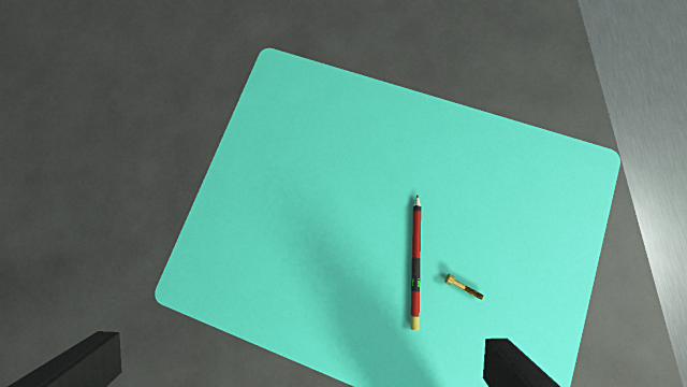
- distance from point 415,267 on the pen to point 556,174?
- 19.2cm
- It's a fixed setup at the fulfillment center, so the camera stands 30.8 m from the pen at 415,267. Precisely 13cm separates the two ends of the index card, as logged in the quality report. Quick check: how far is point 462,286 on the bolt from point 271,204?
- 22.9cm
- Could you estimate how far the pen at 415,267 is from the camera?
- That 30.8 m doesn't fit this picture. I'd estimate 30.8cm.
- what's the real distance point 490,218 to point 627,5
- 127.2cm
